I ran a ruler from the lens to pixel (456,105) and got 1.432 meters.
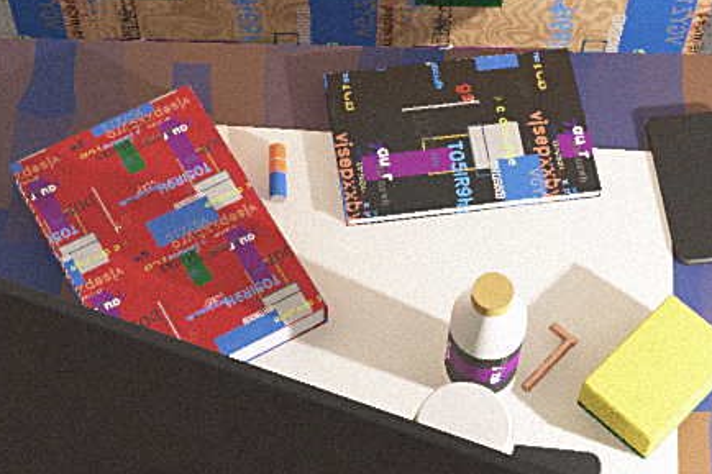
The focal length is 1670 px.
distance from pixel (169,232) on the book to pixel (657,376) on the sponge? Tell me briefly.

Straight-line distance, pixel (169,232) on the book to pixel (657,376) on the sponge: 0.404 meters.

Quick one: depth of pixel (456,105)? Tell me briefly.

The camera sees pixel (456,105) at a depth of 1.432 meters.

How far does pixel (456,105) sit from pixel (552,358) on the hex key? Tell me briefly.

Pixel (552,358) on the hex key and pixel (456,105) are 0.247 meters apart.

